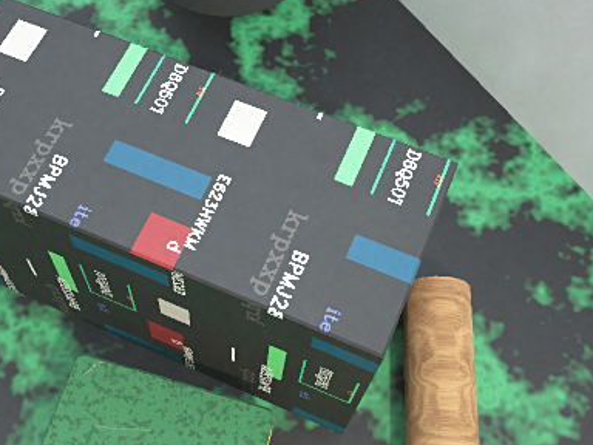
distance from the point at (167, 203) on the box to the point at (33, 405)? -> 113 millimetres.
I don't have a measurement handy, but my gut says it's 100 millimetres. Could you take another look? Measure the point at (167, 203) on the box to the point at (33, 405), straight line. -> 113 millimetres.
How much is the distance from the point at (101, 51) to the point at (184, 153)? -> 46 millimetres.
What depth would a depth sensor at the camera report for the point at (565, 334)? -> 329 millimetres.
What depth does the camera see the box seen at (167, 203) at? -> 238 millimetres.
